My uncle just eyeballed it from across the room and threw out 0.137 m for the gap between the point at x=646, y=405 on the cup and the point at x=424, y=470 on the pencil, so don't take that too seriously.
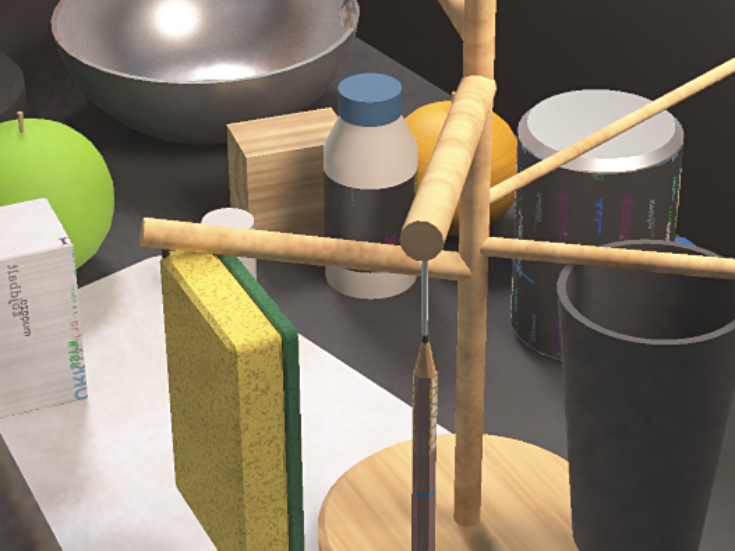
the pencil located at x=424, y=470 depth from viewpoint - 0.668 m.
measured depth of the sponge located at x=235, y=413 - 0.728 m.
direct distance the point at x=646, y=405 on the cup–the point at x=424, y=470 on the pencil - 0.105 m.
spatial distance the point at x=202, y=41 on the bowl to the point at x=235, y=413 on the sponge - 0.535 m.
